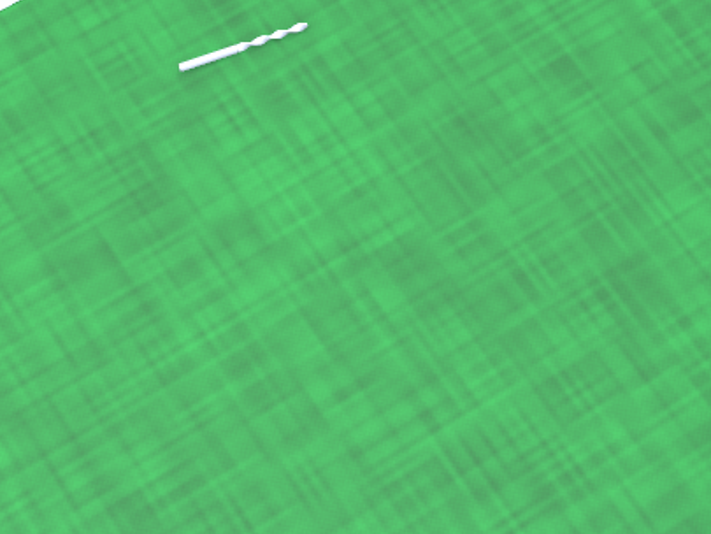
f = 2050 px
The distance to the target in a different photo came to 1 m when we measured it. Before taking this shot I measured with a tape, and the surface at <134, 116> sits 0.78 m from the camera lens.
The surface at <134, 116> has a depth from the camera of 0.78 m.
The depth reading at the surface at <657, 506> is 0.704 m.
